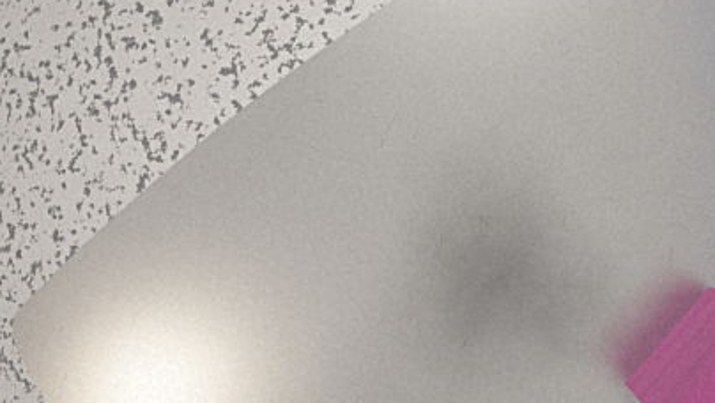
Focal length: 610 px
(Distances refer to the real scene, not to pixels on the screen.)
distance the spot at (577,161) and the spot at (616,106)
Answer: 23 mm
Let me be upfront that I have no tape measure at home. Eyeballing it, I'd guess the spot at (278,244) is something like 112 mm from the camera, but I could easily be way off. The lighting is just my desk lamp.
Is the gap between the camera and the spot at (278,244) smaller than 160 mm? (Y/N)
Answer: N
